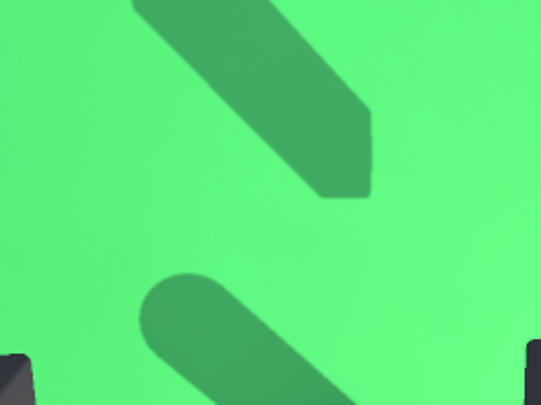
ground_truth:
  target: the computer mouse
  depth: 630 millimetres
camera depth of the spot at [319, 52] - 125 millimetres
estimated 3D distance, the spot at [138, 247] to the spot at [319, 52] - 50 millimetres
